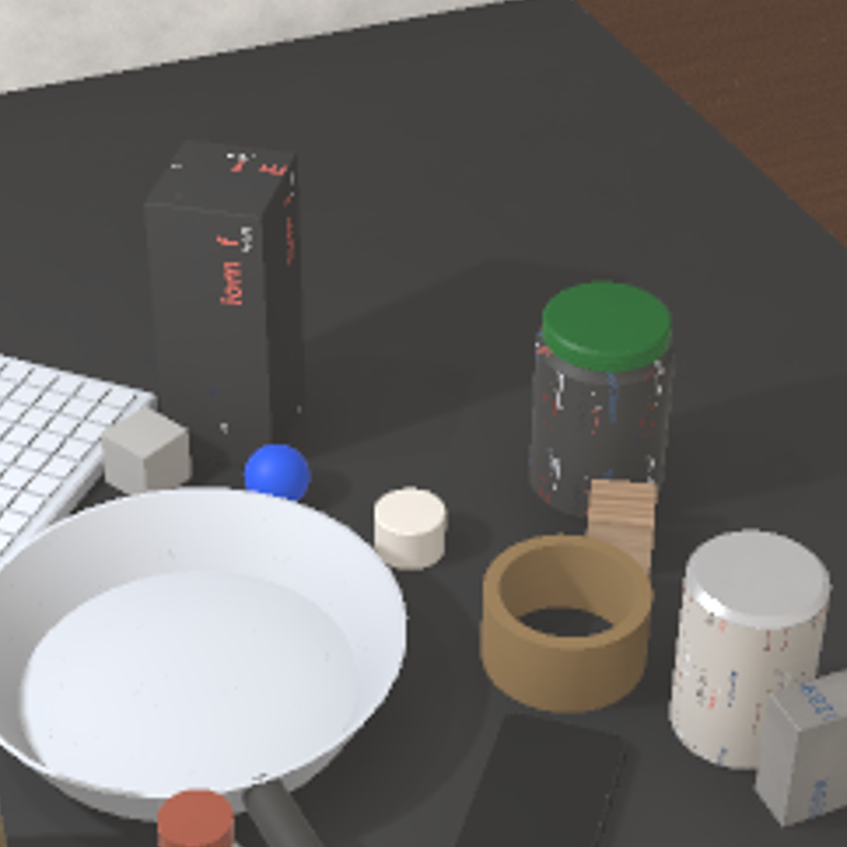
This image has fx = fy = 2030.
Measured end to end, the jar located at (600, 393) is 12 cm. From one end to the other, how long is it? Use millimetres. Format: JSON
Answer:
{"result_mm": 120}
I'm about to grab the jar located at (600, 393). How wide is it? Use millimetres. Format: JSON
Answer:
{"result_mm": 81}
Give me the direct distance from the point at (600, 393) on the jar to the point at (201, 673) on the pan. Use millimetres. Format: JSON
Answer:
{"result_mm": 286}
